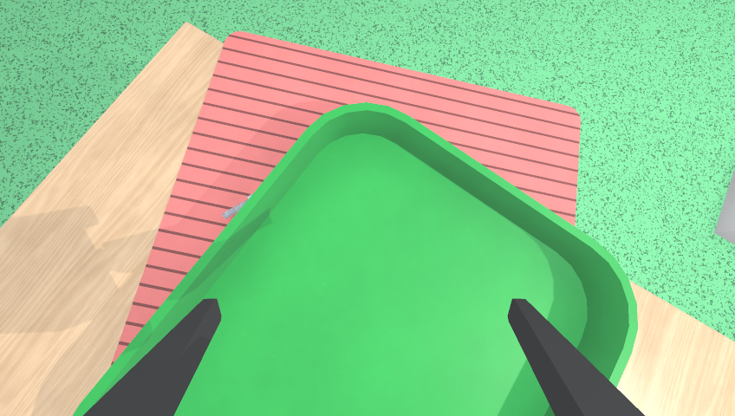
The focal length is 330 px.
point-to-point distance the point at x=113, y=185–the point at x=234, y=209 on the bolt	9.3 centimetres
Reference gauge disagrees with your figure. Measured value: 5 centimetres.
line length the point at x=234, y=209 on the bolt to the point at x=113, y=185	5 centimetres
